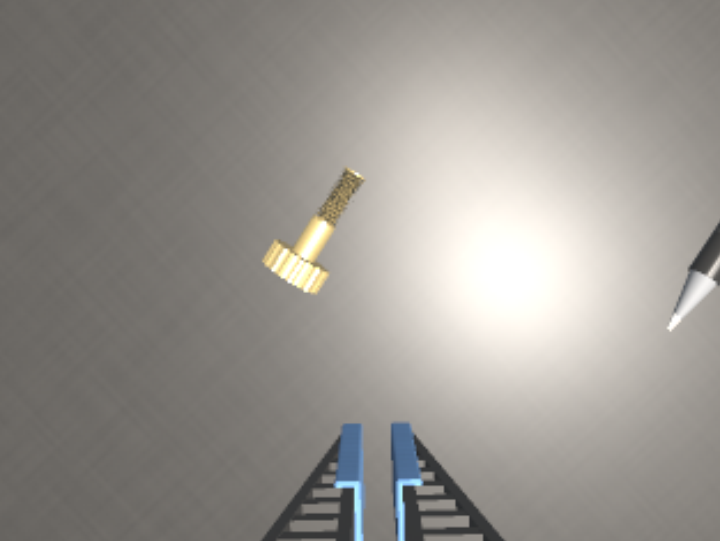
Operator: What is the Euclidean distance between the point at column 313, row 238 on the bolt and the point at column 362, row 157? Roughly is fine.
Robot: 5 centimeters
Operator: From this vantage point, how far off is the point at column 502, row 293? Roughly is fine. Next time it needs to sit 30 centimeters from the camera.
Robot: 29 centimeters
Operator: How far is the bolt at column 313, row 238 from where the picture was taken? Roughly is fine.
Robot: 27 centimeters
